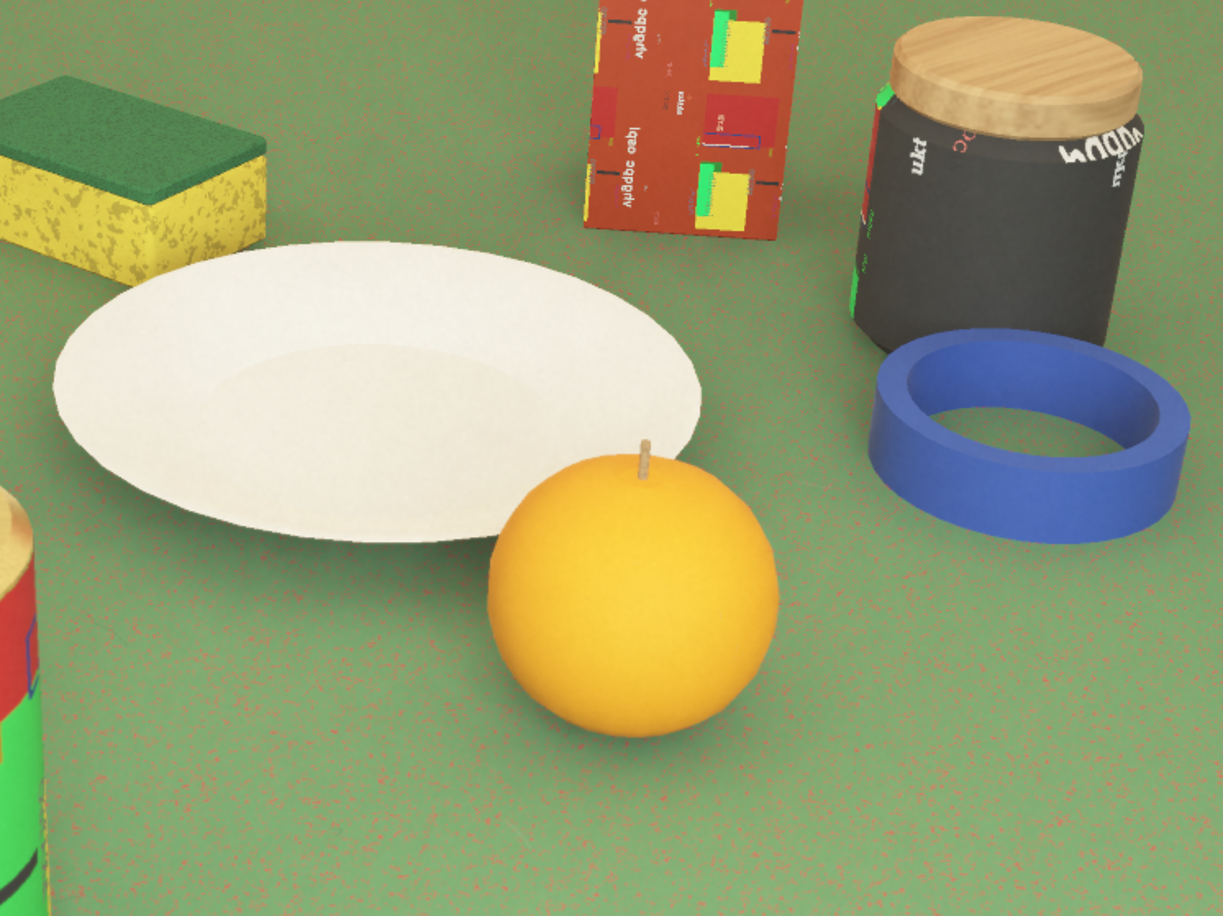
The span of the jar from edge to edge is 8.3 centimeters.
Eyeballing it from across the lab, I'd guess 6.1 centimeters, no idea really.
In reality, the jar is 8.3 centimeters wide.
